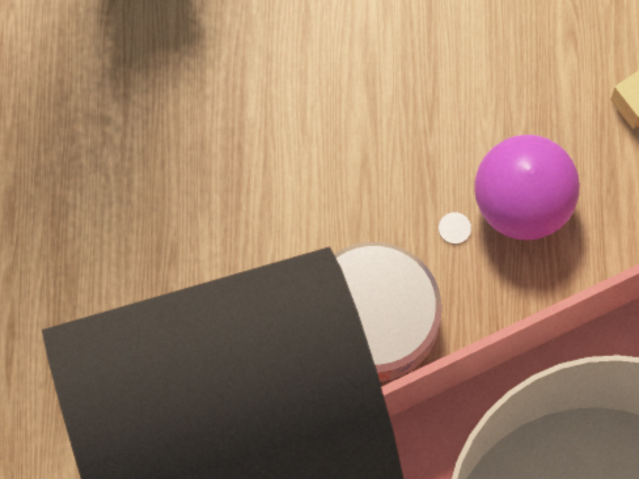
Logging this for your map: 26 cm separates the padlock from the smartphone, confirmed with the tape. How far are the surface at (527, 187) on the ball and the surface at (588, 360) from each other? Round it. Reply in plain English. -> About 14 cm, straight-line.
